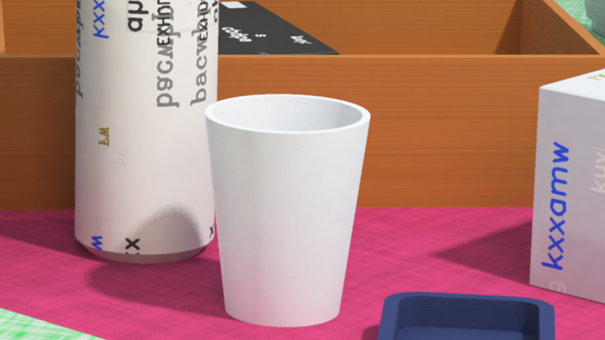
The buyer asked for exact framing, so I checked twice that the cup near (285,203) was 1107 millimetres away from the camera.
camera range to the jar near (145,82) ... 1183 millimetres
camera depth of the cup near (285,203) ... 1107 millimetres
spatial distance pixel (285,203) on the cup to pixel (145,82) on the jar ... 111 millimetres
